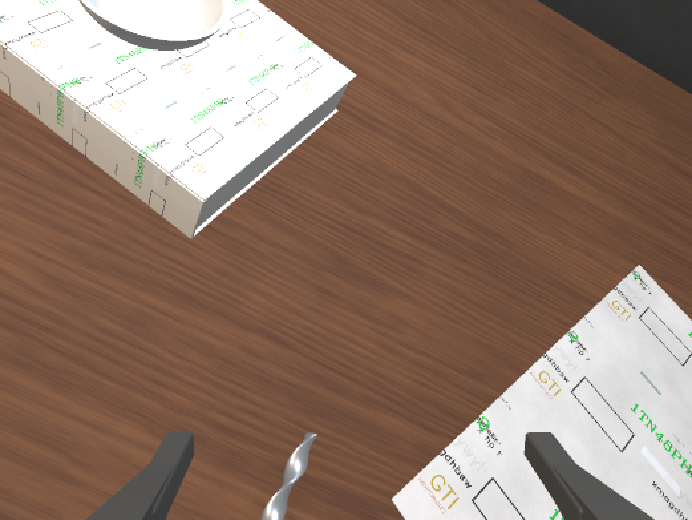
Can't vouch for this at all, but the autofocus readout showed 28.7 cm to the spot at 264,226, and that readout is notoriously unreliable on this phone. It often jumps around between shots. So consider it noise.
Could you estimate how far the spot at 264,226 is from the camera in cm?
31.6

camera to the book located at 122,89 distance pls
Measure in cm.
28.4

